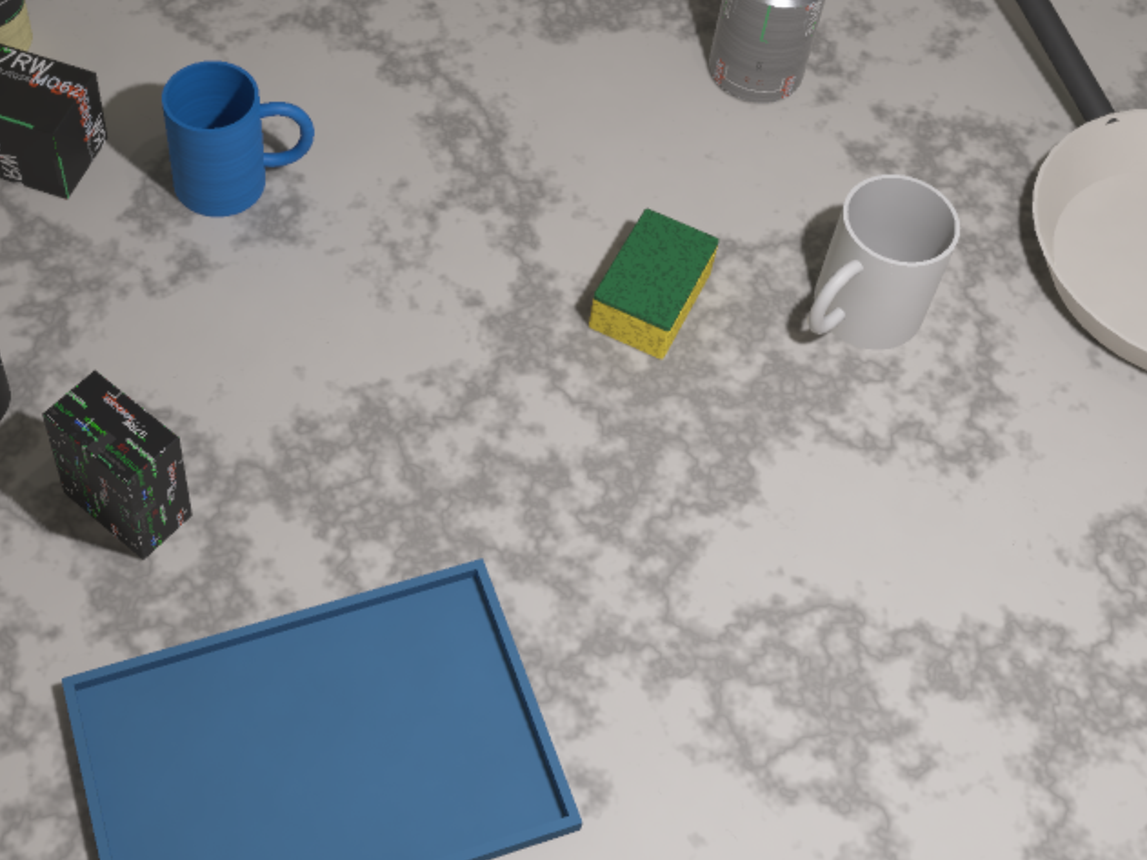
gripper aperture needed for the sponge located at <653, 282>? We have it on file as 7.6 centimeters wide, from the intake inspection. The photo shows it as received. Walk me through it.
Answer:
Actual size = 7.6 cm (given)
There's nothing to calculate: the width is 7.6 cm.
